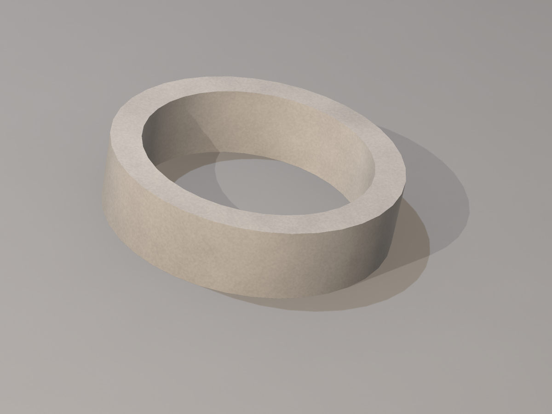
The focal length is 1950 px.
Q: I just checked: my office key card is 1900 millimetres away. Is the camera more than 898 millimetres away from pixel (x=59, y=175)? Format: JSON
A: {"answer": false}
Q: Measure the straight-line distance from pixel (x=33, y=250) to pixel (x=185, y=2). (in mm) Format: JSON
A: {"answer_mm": 190}
